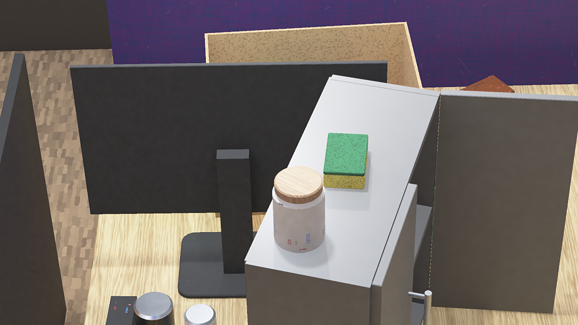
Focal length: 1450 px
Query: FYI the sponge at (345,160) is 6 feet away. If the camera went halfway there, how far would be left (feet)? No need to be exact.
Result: 3 feet
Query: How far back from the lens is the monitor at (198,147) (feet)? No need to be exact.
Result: 7 feet
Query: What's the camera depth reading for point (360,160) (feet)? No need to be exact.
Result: 6 feet
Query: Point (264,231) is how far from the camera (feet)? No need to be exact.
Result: 6 feet
